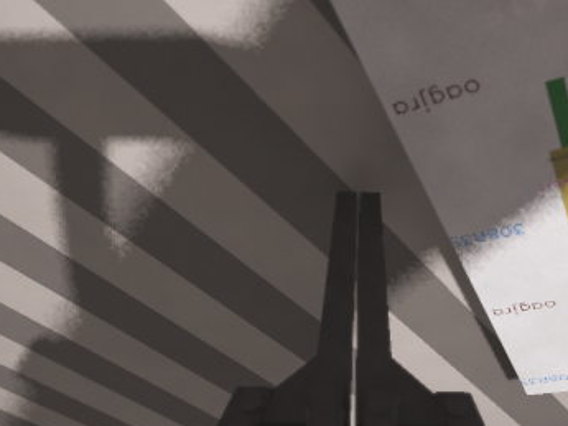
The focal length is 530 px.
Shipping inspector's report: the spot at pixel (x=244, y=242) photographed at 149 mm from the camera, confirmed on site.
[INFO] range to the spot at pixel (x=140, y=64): 110 mm
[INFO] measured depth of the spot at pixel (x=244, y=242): 149 mm
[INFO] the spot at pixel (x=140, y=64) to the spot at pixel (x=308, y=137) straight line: 38 mm
